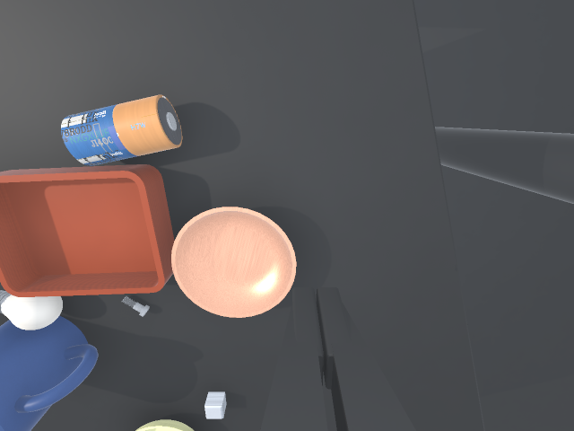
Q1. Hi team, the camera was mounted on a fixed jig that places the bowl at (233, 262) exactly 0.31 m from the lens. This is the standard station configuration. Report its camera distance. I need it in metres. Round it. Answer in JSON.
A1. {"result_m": 0.31}

